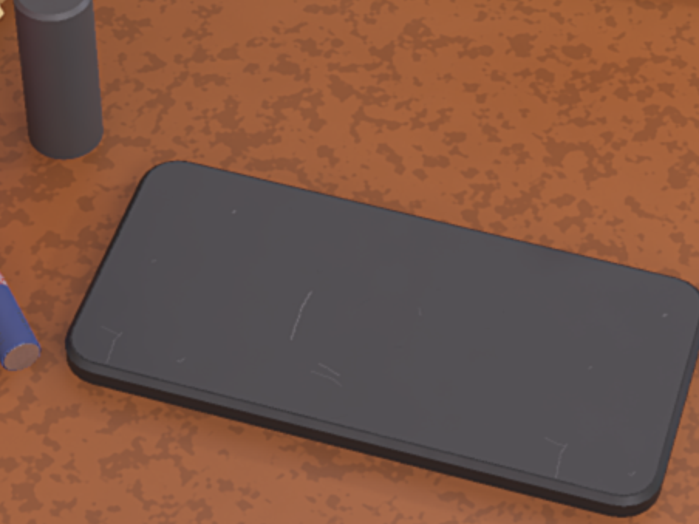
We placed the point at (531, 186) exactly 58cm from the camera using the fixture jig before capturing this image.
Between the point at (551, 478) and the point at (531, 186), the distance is 8cm.
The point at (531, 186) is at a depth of 58cm.
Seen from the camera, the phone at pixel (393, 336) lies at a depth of 54cm.
